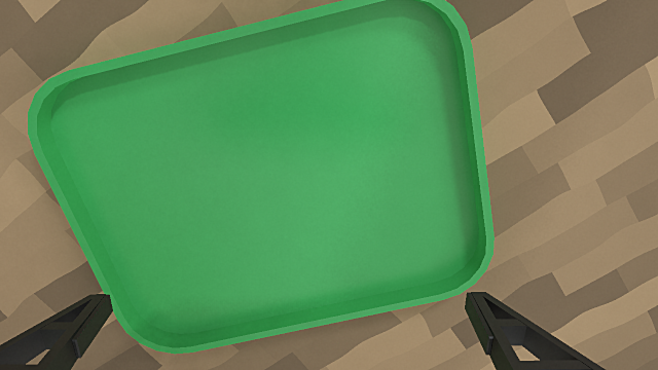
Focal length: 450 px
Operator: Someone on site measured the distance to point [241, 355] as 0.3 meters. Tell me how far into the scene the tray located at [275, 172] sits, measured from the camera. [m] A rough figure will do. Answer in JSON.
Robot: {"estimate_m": 0.25}
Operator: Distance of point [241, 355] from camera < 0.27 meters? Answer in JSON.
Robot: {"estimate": false}
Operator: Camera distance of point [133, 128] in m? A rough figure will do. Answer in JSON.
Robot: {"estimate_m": 0.24}
